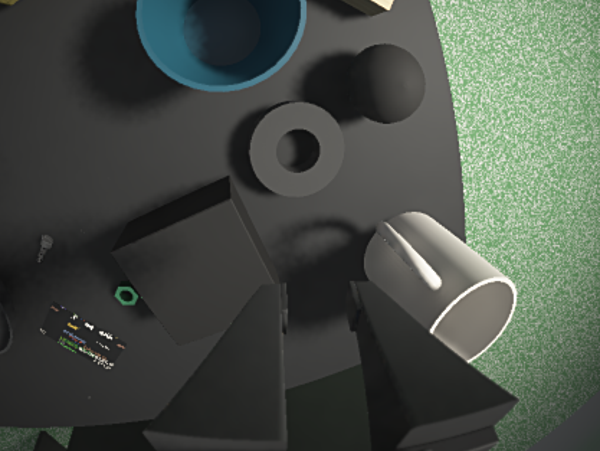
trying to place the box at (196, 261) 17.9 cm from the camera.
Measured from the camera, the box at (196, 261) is 21.8 cm away.
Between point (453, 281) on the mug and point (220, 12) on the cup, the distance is 24 cm.
